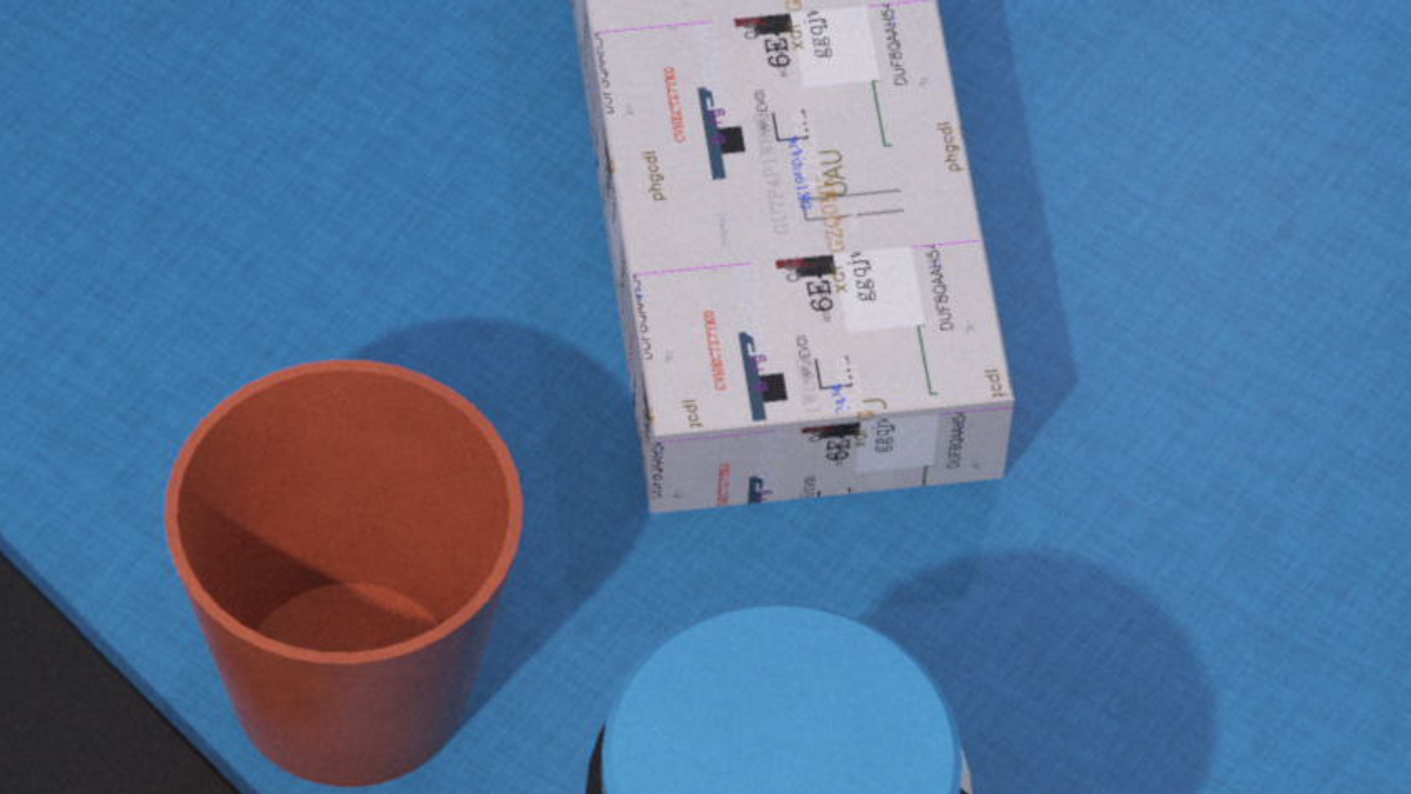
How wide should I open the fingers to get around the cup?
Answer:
0.08 m
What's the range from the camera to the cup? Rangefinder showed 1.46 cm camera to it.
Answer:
1.46 cm can't be right. It looks like about 1.46 m.
